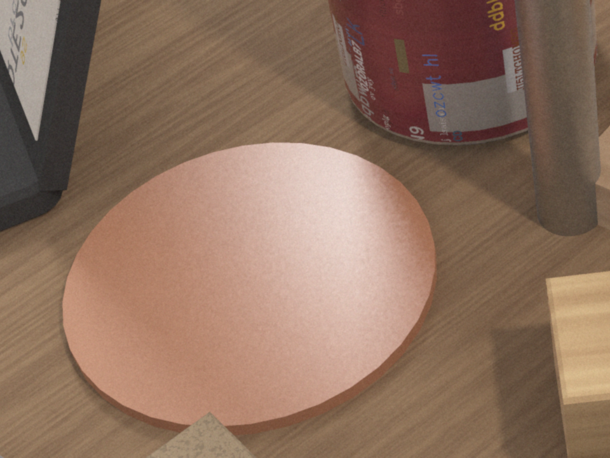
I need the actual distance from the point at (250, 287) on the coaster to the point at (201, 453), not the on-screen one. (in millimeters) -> 81
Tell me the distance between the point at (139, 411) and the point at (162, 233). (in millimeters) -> 62
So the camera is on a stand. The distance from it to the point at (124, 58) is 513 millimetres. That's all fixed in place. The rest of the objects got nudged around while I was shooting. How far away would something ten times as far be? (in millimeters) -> 5130
